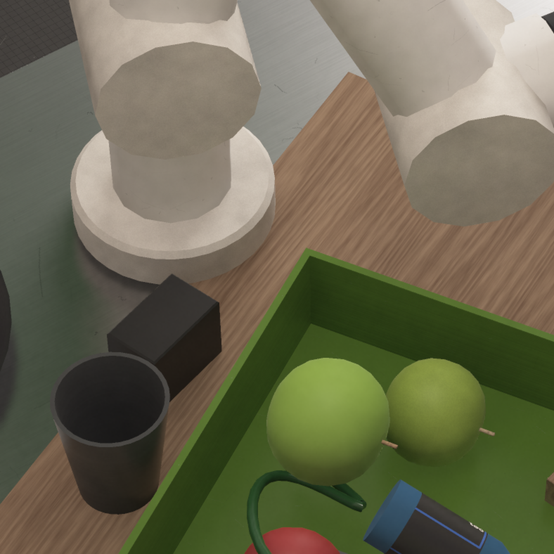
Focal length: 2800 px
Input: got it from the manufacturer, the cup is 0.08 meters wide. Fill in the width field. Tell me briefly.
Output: Based on your figure, 0.08 meters.
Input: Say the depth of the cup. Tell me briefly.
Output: Depth: 2.11 meters.
